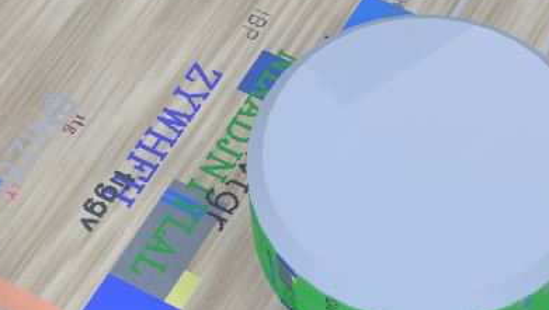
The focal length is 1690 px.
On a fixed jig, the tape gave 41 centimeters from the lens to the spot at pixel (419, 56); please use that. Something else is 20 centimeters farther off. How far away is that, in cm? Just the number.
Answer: 61
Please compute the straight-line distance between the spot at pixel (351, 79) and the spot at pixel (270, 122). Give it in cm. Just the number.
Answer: 2.3
